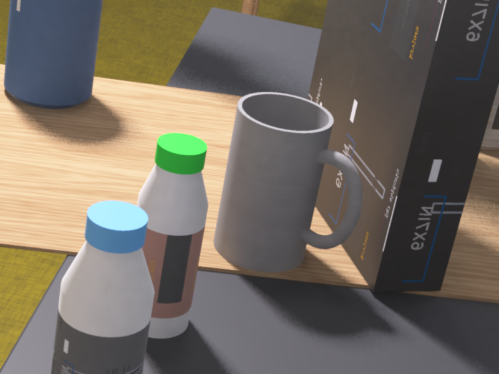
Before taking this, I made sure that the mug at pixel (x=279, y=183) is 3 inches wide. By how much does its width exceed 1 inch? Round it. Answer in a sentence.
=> Going by the figure you gave, it's 2 inches.
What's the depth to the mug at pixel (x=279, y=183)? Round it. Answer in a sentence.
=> That's 24 inches.
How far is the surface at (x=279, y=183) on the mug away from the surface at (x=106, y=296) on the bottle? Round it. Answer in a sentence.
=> It comes to 8 inches.
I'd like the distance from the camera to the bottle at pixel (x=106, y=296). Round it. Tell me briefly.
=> Depth: 18 inches.
